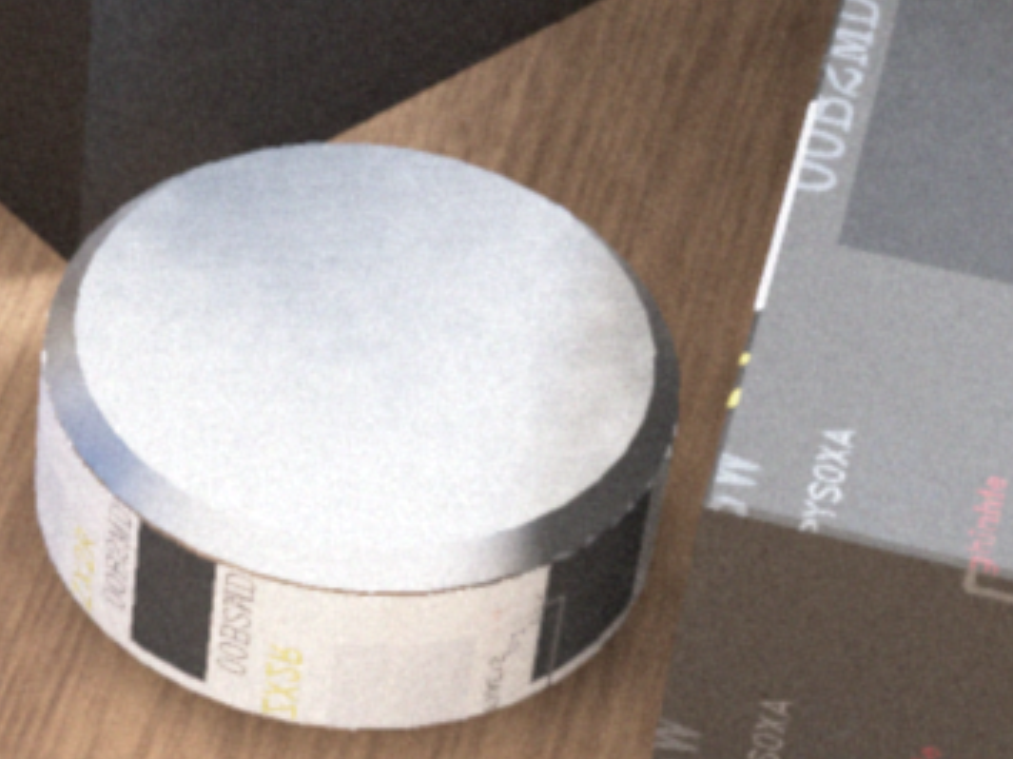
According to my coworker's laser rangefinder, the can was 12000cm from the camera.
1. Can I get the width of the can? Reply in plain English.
8.2cm
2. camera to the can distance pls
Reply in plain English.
It looks closer to 57.4cm, so I'd double-check that 12000cm.
